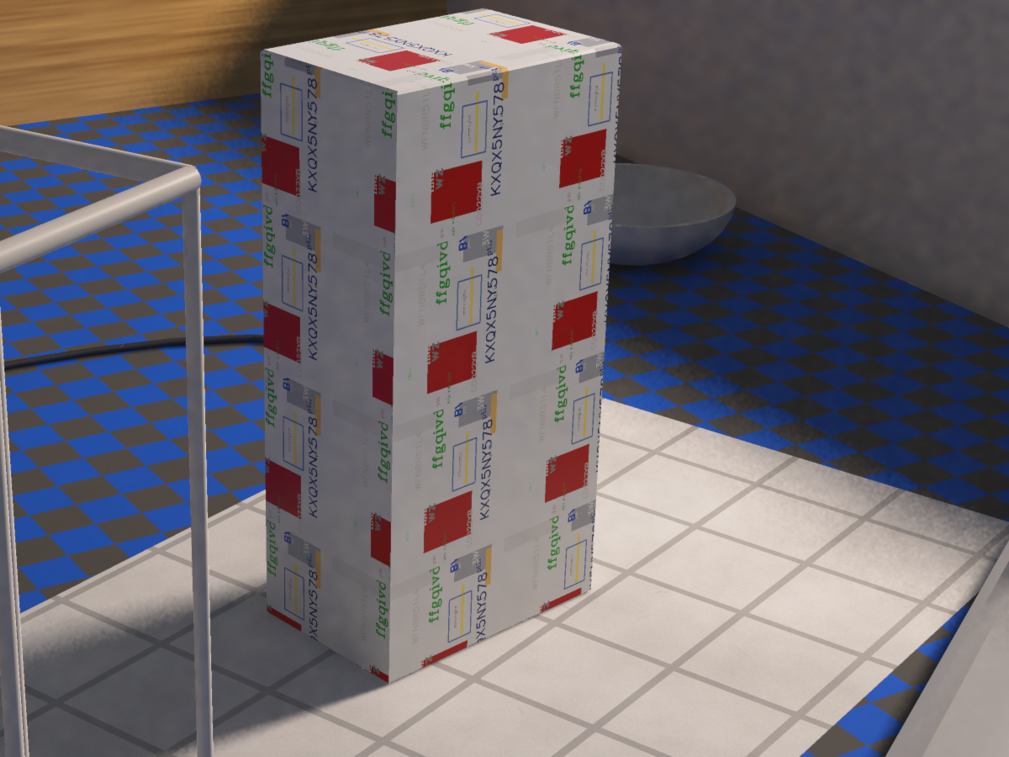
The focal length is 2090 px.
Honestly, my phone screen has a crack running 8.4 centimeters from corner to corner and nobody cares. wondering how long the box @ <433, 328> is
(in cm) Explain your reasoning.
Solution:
Depth ≈ 63.1 cm
Opposite edges: (441, 16), (441, 659)
Size in the image = 659 − 16 = 643 px
Actual size = depth × size in the image / focal length = 63.1 × 643 / 2090 = 19.4 cm
